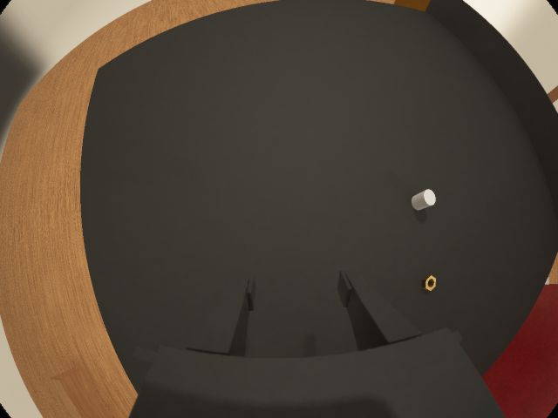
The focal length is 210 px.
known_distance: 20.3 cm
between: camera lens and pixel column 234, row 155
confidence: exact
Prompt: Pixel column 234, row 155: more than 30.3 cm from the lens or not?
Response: nope

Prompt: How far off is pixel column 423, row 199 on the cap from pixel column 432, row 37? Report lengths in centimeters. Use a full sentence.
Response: The Euclidean distance from pixel column 423, row 199 on the cap to pixel column 432, row 37 measures 46.4 cm.

